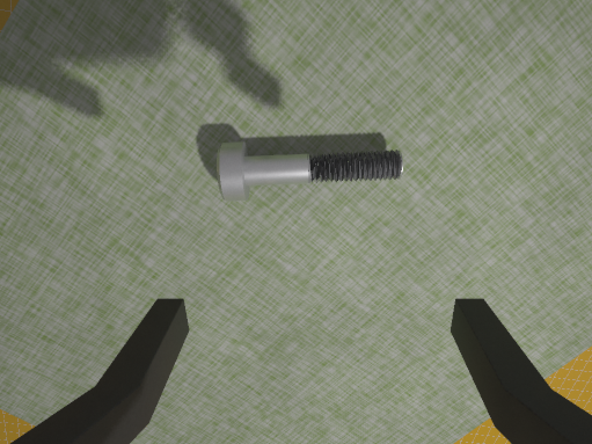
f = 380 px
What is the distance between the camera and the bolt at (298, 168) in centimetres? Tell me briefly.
Looks like 18.9cm.
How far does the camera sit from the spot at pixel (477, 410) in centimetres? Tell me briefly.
29.5cm from the camera.
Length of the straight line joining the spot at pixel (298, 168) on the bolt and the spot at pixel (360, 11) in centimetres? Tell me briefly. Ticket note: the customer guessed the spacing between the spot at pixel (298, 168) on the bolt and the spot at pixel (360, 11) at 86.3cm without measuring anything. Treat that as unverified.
I'd say 8.3cm.
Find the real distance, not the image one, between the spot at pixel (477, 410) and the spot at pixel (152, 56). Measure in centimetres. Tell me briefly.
About 32.7cm.
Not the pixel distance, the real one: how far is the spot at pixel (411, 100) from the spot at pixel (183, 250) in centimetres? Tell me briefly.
~15.8cm
